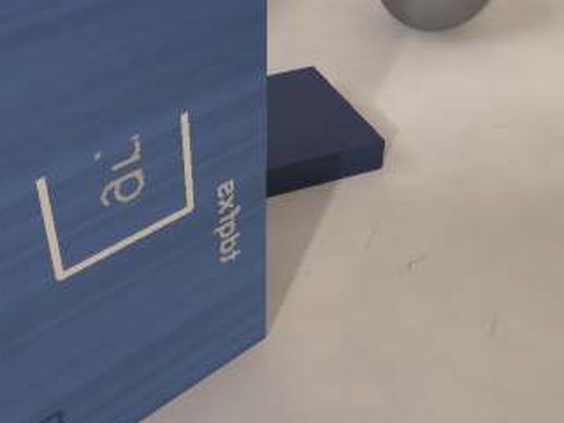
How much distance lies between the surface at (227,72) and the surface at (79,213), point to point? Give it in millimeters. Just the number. 33
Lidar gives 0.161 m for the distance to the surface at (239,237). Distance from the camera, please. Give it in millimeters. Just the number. 161
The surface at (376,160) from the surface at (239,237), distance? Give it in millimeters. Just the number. 85
